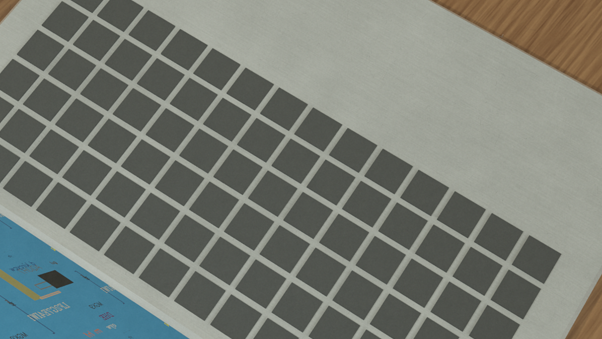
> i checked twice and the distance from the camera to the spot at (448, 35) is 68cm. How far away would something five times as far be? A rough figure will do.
340cm
